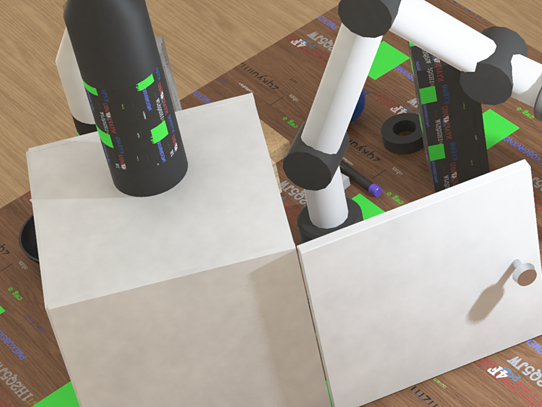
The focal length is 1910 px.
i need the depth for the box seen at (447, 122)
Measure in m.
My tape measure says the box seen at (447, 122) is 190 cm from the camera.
1.9 m

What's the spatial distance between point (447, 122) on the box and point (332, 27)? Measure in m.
0.34 m

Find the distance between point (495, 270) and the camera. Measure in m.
1.71 m

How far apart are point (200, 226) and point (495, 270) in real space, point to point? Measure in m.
0.27 m

